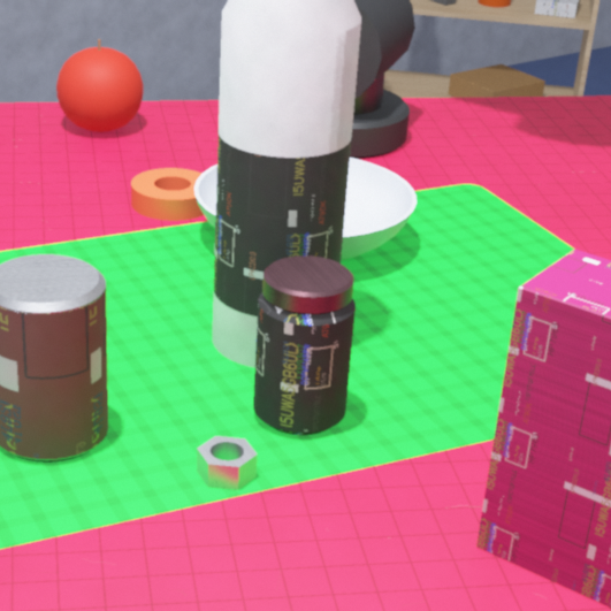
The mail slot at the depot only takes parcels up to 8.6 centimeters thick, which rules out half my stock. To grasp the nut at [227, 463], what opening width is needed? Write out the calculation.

Distance from the camera ≈ 83.3 cm
Opposite edges: (197, 461), (256, 464)
Size in pixels = √((256 − 197)² + (464 − 461)²) = 59 px
Focal length ≈ 1380 px
Real size = distance from the camera × size in pixels ÷ focal length = 83.3 × 59 ÷ 1380 = 3.6 cm
